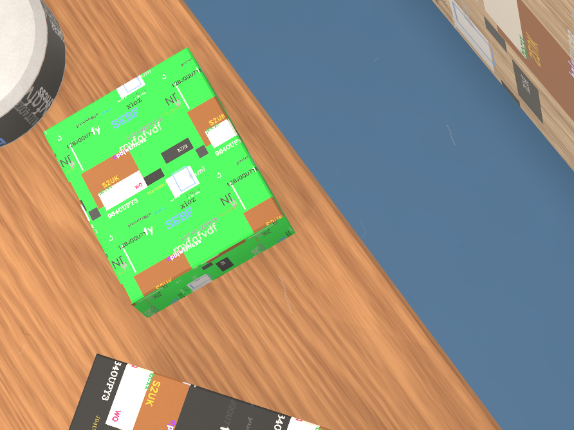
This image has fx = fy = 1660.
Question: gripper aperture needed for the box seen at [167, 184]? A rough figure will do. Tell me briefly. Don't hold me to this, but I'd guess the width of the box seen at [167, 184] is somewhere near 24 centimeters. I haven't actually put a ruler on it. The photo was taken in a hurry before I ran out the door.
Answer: It measures about 7 centimeters.

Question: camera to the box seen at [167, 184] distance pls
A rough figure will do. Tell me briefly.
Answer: The depth is 70 centimeters.

